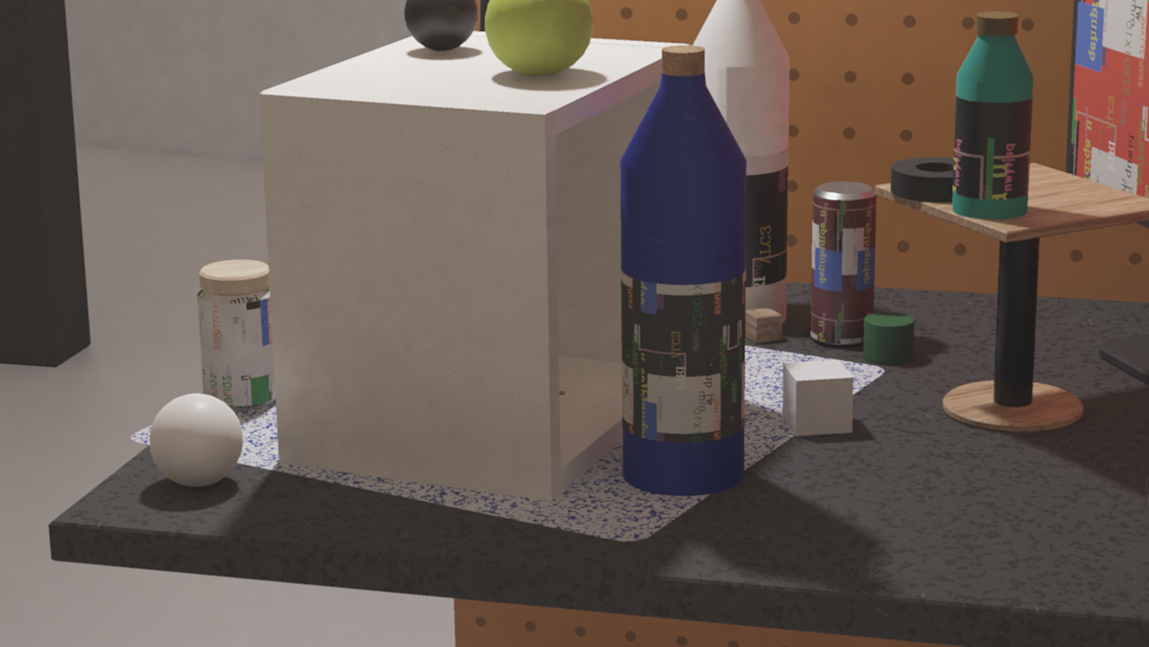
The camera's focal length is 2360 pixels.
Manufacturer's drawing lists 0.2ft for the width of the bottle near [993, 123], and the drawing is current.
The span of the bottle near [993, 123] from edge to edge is 0.2ft.
